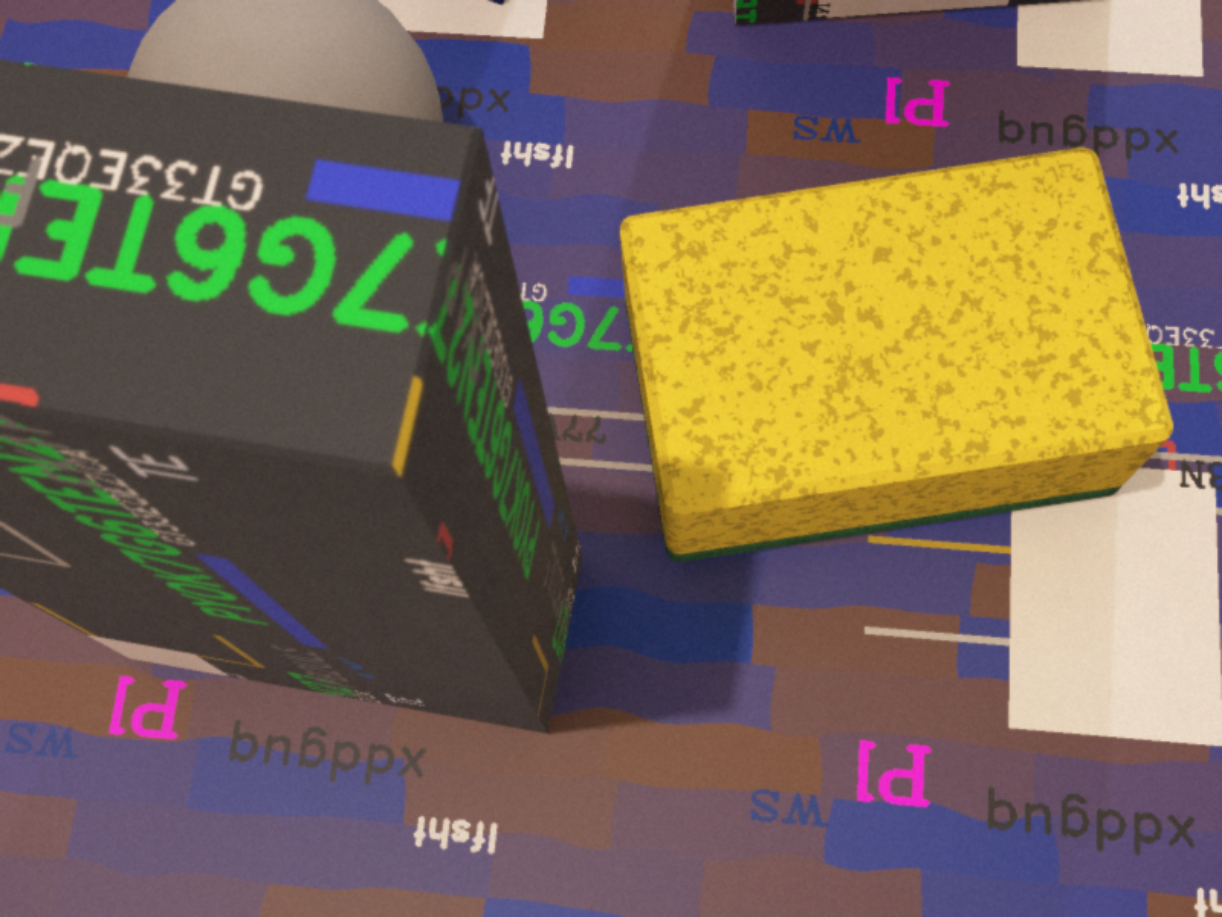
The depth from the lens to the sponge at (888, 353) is 29.6 centimetres.
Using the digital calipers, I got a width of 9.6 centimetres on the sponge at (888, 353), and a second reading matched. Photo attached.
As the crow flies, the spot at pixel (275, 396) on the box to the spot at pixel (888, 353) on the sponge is 16.8 centimetres.
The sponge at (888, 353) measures 9.6 centimetres across.
